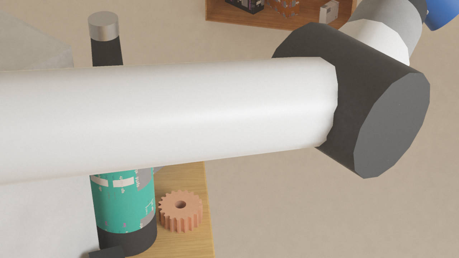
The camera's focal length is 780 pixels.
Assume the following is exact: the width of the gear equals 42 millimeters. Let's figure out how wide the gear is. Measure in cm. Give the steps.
Real span = 4.2 cm (your figure)
So the width is 4.2 cm.
